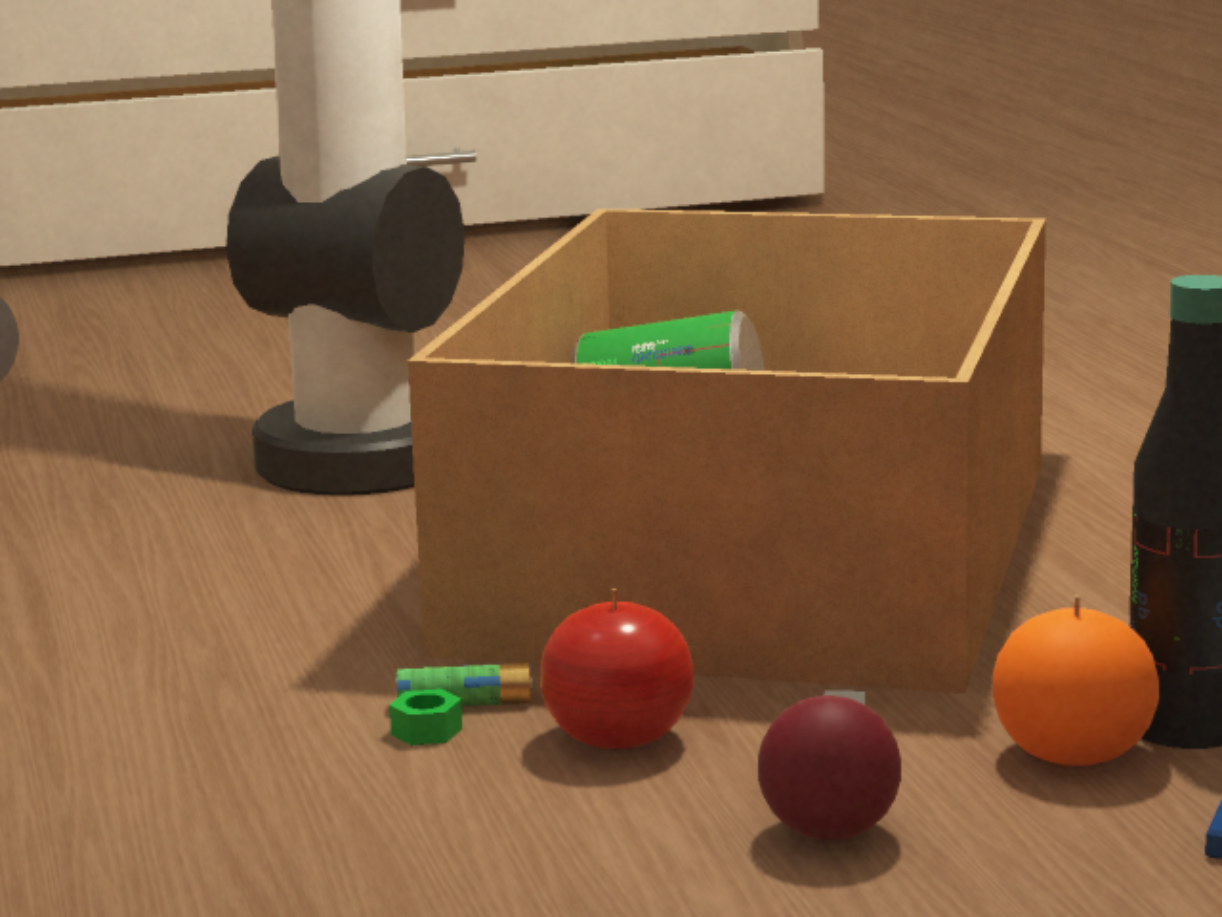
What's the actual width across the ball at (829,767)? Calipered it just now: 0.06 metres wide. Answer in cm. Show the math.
True size = 6.0 cm (from the question)
Answer: 6.0 cm
